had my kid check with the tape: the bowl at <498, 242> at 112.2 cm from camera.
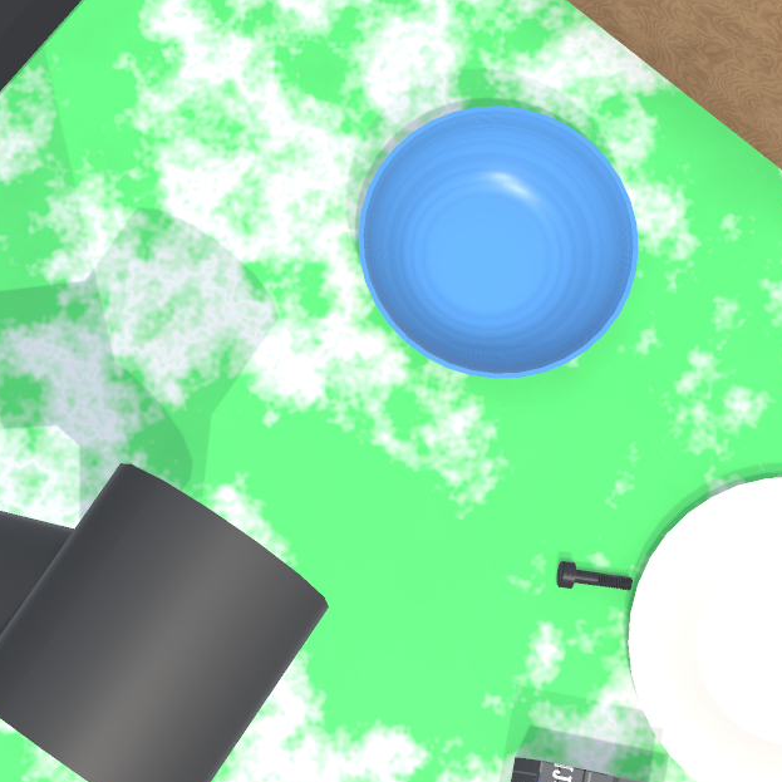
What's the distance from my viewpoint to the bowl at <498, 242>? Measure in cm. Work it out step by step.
Depth ≈ 112.2 cm (as stated)
Answer: 112.2 cm
